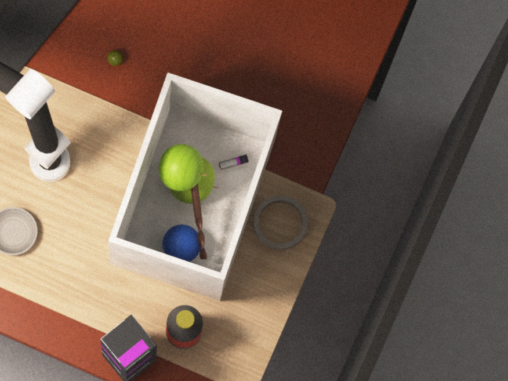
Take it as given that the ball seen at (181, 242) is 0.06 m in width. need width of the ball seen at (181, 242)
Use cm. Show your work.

Physical span ≈ 6.0 cm (from the question)
So the width is 6.0 cm.
